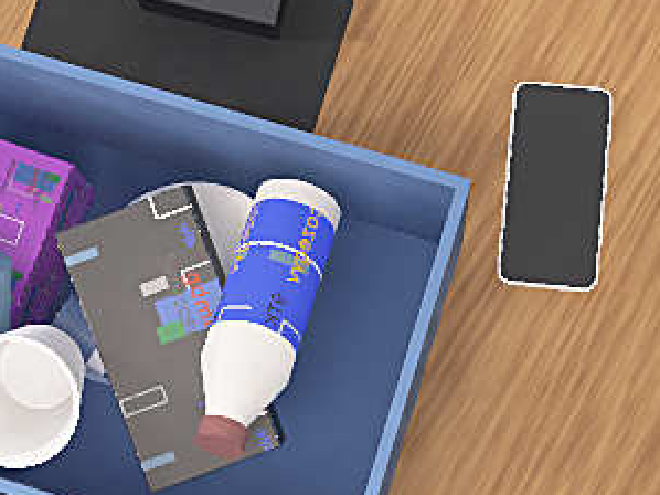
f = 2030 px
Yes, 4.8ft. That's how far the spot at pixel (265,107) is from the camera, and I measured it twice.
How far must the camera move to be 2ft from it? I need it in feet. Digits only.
2.8
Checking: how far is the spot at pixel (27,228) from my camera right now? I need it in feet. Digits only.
4.4
